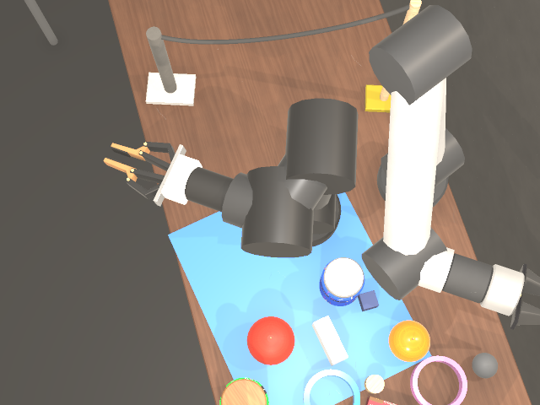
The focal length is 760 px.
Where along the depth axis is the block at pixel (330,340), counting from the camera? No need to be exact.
128 cm
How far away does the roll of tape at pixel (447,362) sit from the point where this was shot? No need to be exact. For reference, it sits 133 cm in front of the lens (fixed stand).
133 cm
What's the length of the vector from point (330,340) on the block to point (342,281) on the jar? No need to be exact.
11 cm
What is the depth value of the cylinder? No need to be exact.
132 cm
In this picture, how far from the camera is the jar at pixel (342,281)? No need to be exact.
130 cm
